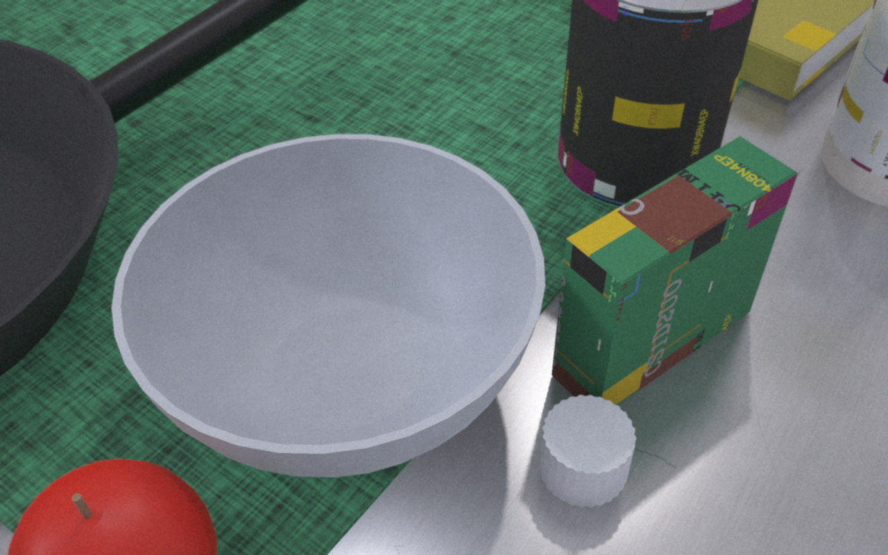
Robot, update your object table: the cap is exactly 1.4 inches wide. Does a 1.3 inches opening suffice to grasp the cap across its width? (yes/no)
No.

